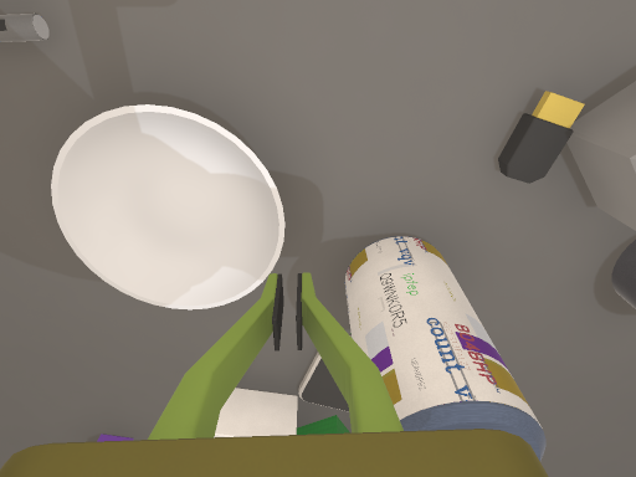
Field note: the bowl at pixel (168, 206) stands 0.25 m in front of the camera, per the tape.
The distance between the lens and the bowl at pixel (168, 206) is 0.25 m.
